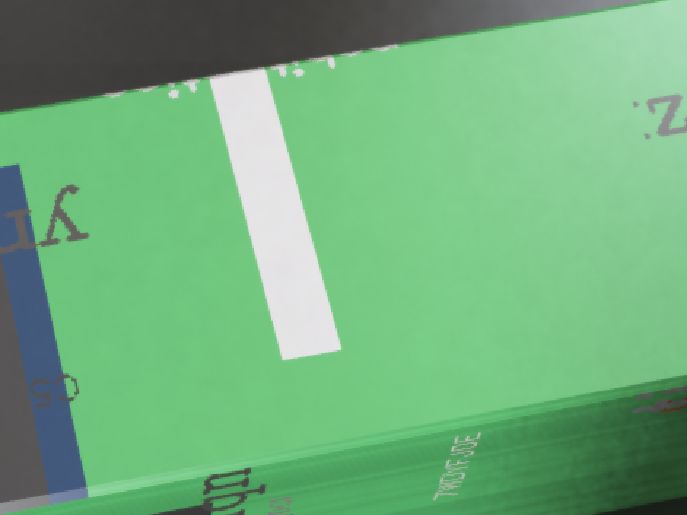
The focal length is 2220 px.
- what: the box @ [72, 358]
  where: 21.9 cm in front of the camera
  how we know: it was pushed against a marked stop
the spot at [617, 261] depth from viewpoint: 23 cm.
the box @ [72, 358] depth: 21.9 cm.
